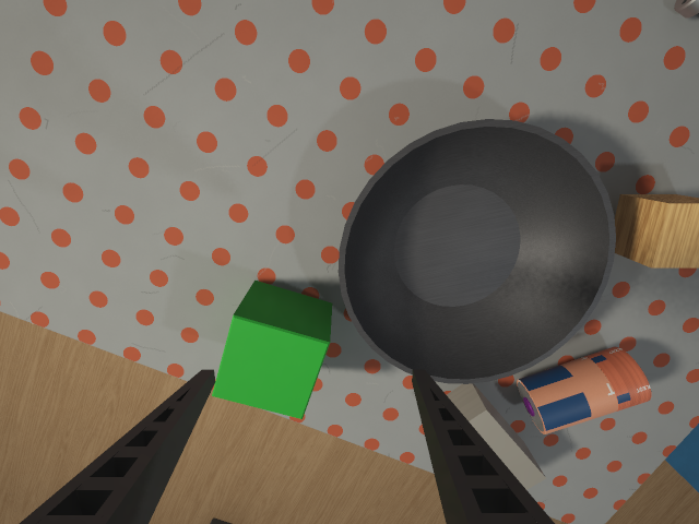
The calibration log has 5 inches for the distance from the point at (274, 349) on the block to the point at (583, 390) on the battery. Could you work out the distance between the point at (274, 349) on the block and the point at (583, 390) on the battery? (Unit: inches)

5 inches

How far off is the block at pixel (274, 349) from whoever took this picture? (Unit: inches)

5.1 inches

